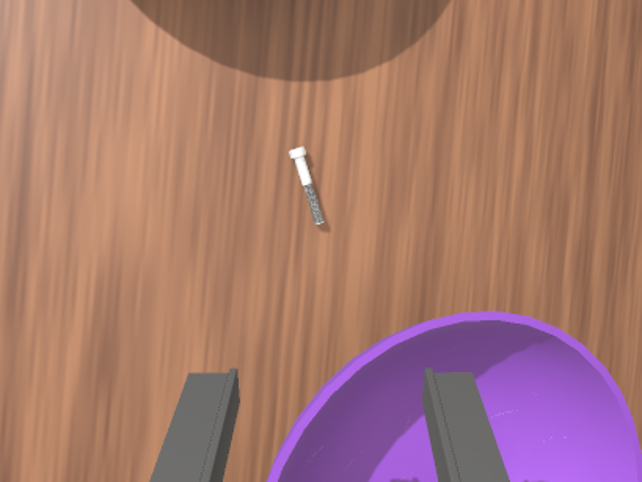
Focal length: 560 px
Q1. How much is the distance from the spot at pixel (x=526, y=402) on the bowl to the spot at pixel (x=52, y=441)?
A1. approx. 183 millimetres

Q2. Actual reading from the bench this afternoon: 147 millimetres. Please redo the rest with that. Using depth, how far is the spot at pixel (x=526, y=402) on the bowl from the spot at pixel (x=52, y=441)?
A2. 147 millimetres

